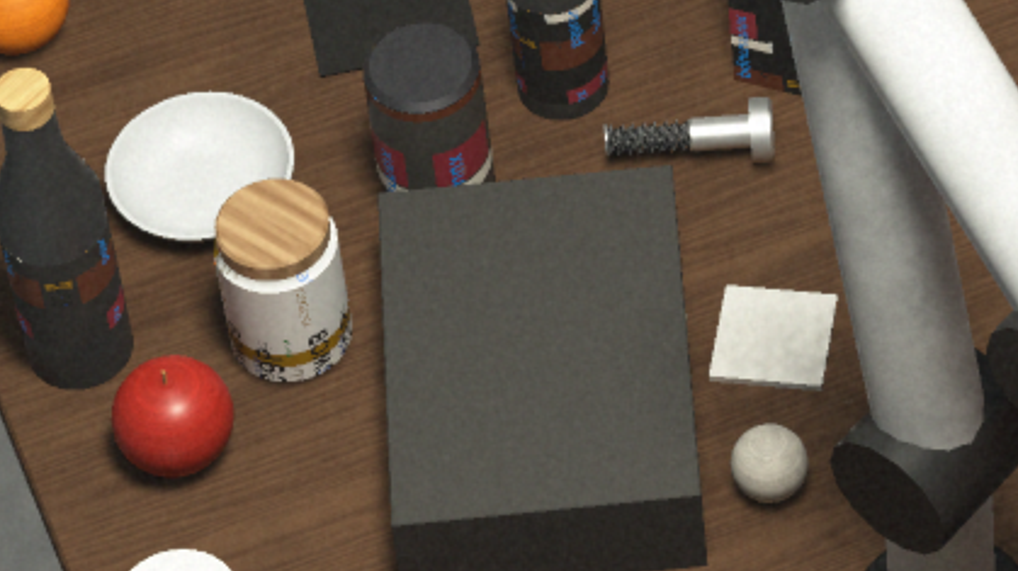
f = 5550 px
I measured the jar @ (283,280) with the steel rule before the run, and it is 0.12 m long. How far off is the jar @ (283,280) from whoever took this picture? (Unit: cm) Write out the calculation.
True span = 12.0 cm (given)
Opposite edges: (264, 180), (298, 381)
Span in the image = √((298 − 264)² + (381 − 180)²) = 204 px
Distance = focal length × true span / span in the image = 5550 × 12.0 / 204 = 326.5 cm
